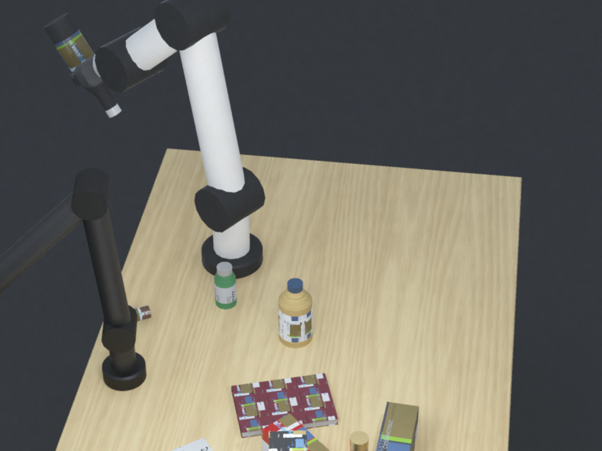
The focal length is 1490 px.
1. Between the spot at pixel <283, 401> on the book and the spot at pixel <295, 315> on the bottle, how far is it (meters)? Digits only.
0.2
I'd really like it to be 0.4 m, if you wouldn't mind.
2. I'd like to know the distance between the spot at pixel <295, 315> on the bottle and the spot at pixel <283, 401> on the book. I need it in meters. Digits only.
0.2
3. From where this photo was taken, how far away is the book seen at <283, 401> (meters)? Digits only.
2.7
